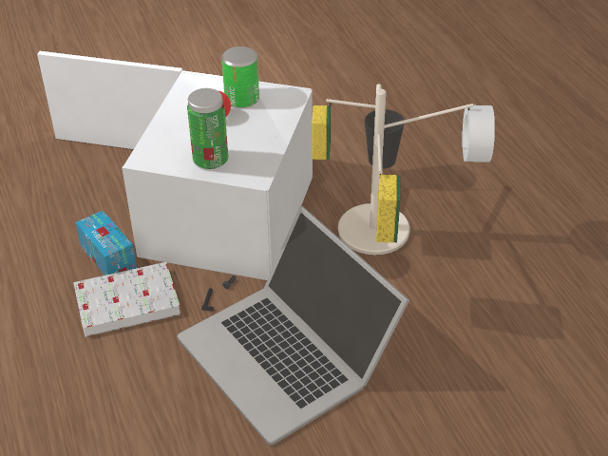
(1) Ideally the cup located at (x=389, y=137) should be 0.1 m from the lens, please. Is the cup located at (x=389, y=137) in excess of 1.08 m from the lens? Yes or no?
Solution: yes
